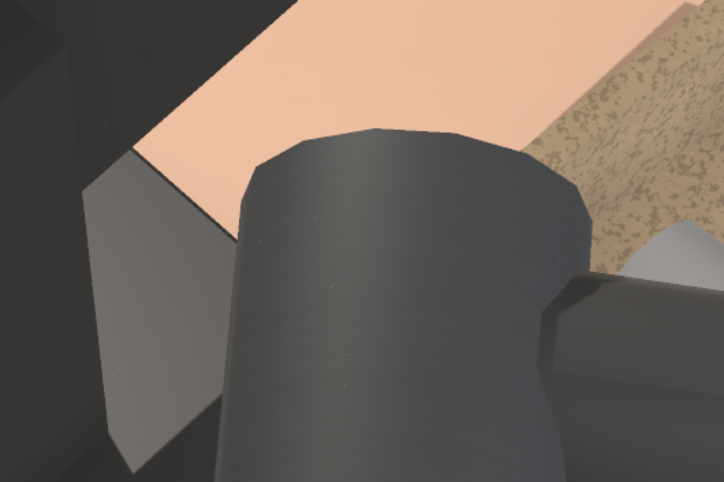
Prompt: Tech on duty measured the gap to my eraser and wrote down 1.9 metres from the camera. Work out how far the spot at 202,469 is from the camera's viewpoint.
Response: 1.92 metres

